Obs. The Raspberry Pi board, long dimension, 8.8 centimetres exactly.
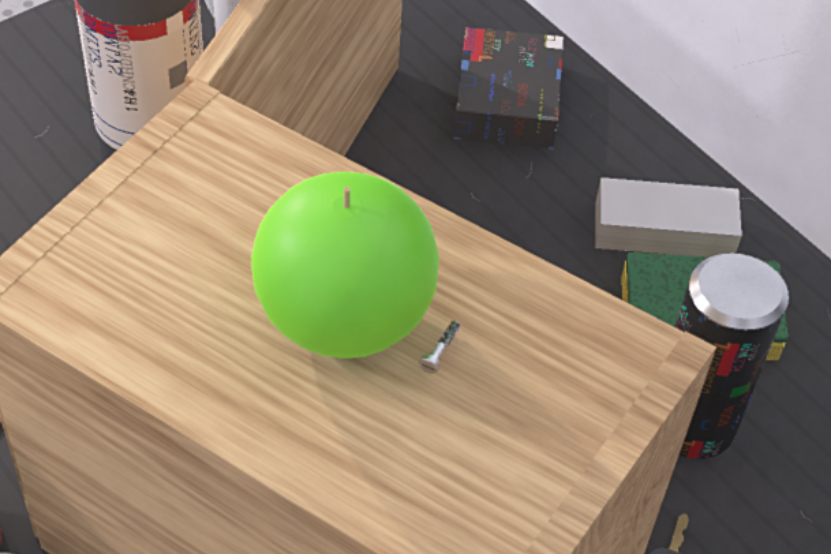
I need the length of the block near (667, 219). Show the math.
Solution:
Distance ~ 99.8 cm
Opposite edges: (597, 212), (739, 224)
Size in pixels = sqrt((739 - 597)**2 + (224 - 212)**2) = 143 px
Focal length ~ 1530 px
Real size = distance * size in pixels / focal length = 99.8 * 143 / 1530 = 9.3 cm
